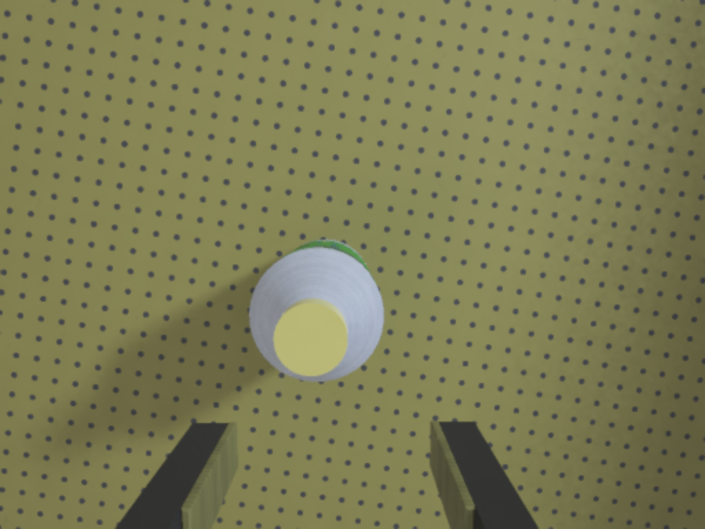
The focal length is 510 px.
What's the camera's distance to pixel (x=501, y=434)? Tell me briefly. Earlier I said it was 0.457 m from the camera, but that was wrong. 0.378 m from the camera.
